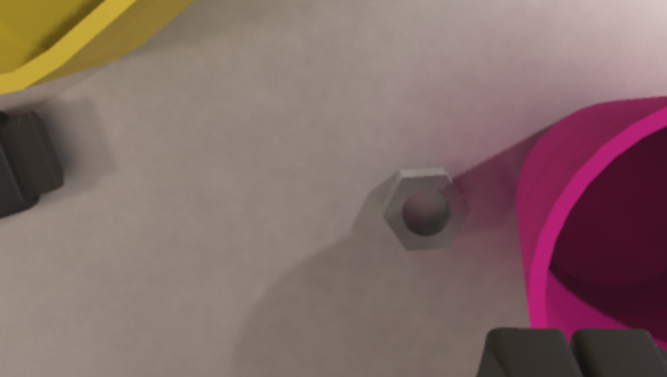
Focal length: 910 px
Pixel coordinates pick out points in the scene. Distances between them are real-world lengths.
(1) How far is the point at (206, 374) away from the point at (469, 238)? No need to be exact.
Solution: About 8cm.
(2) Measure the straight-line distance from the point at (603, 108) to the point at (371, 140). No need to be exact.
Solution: About 6cm apart.
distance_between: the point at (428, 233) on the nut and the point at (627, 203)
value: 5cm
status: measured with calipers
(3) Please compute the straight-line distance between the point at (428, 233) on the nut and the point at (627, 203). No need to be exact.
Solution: From what you told me, 5cm.
